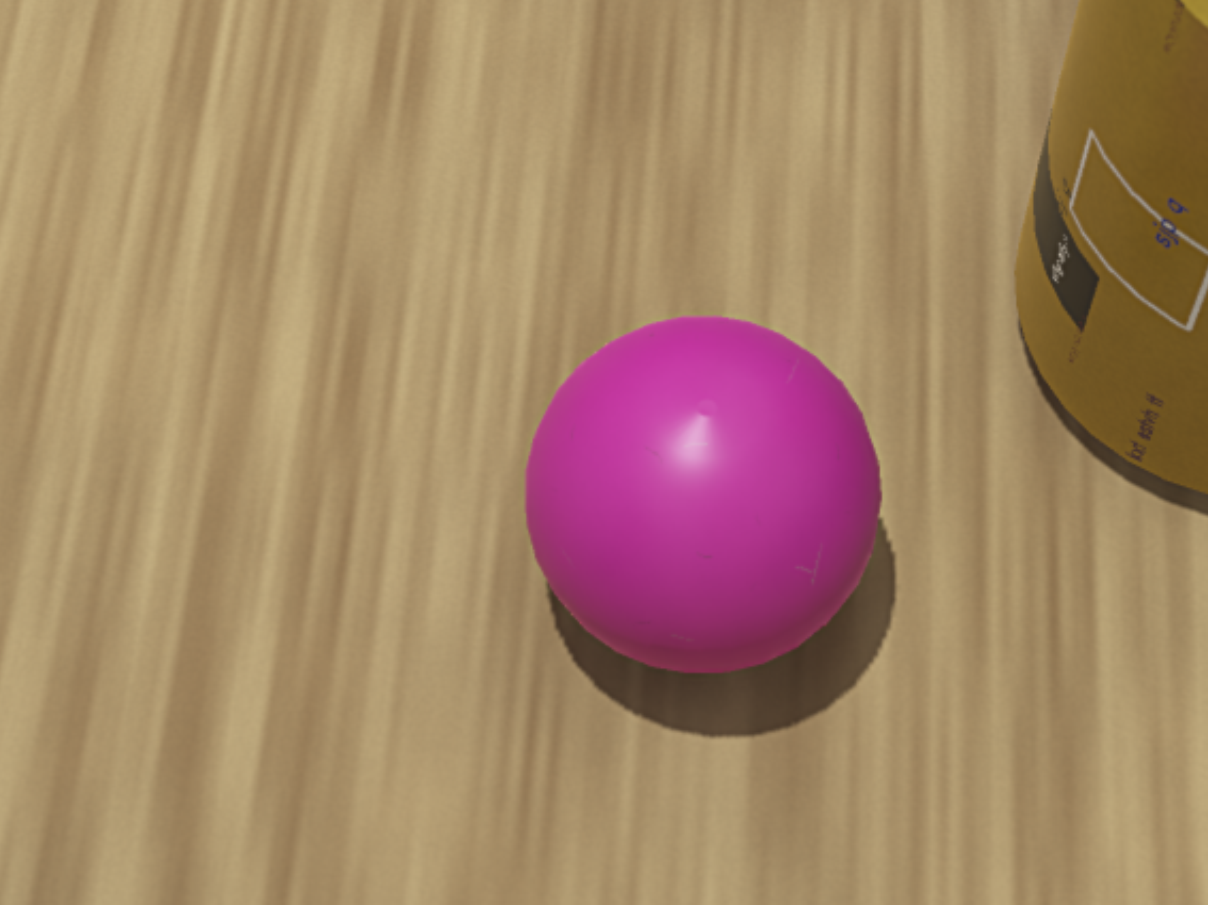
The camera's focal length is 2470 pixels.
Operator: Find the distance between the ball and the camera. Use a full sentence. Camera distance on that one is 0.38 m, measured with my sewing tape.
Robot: The ball sits 0.38 m from the camera.
